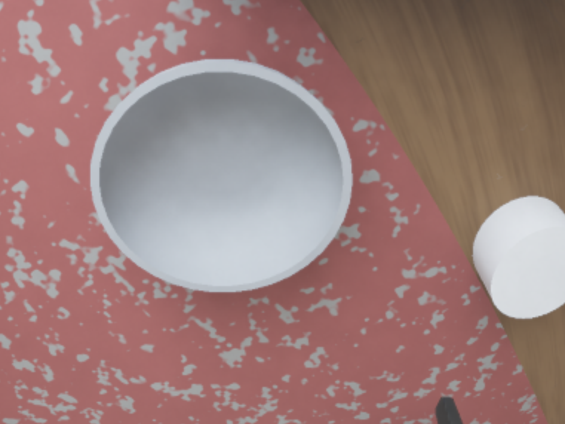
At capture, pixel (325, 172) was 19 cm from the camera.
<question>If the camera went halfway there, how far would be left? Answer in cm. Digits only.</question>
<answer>9.5</answer>
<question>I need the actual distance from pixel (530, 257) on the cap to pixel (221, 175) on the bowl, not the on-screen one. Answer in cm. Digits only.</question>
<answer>12.7</answer>
